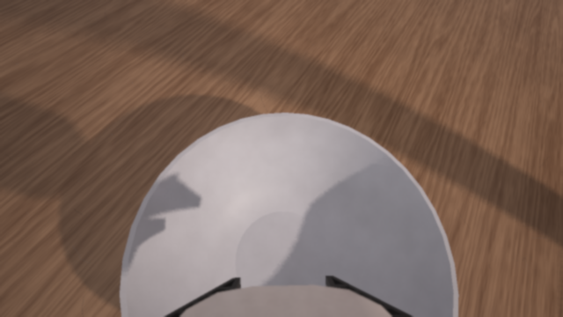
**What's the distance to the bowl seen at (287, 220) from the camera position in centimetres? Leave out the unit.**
23.1

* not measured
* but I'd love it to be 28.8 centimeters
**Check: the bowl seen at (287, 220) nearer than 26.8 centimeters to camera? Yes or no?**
Yes

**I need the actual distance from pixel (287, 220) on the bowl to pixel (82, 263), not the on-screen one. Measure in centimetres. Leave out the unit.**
16.4

